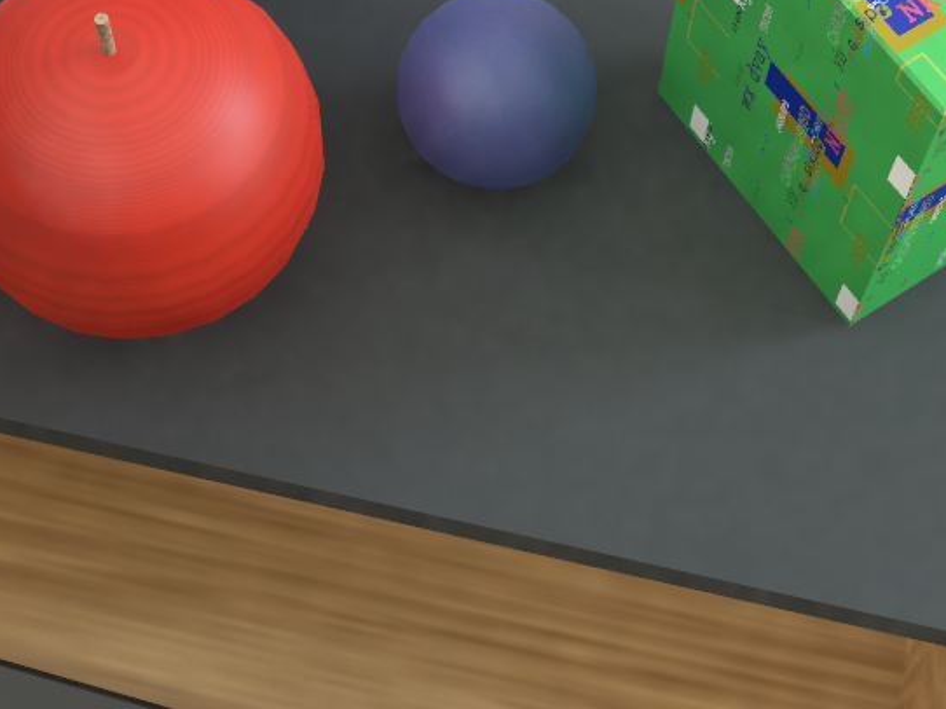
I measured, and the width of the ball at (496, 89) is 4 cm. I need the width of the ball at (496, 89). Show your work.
Real size = 4.0 cm (your figure)
No estimate is needed, so the answer is 4.0 cm.
